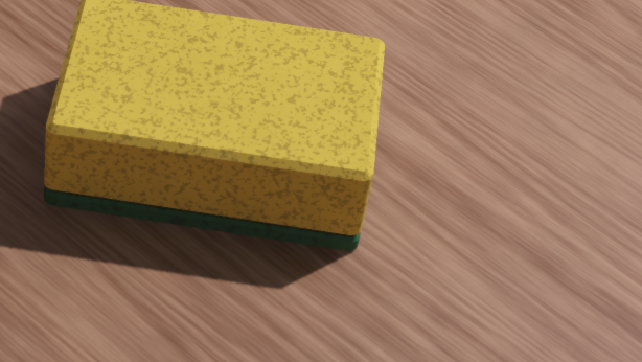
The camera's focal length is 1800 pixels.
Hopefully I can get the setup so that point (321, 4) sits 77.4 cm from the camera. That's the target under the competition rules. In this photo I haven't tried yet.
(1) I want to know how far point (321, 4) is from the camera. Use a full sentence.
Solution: Seen from the camera, point (321, 4) lies at a depth of 61.8 cm.
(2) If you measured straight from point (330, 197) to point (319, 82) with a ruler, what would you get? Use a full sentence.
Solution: The distance from point (330, 197) to point (319, 82) is 3.9 cm.
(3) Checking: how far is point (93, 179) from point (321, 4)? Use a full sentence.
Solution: The segment joining point (93, 179) and point (321, 4) has a length of 12.8 cm.
